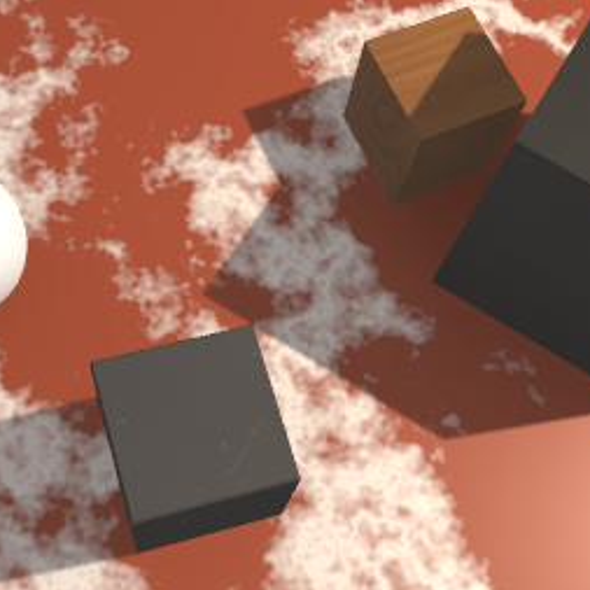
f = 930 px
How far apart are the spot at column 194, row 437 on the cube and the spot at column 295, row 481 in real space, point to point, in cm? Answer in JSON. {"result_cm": 2}
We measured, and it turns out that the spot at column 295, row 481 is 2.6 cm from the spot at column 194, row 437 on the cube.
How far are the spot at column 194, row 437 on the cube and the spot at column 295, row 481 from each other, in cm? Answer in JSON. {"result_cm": 2.6}
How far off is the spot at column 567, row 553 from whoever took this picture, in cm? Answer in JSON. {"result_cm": 25.9}
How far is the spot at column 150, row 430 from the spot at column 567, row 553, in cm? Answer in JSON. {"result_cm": 12.6}
